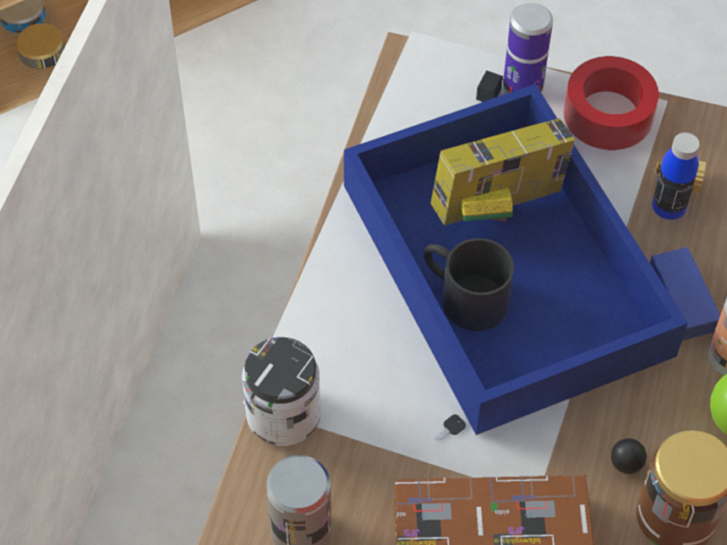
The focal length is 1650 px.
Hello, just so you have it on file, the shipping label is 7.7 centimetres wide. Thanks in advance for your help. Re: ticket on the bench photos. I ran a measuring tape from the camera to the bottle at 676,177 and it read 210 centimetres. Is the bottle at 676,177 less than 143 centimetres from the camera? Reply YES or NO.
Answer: NO
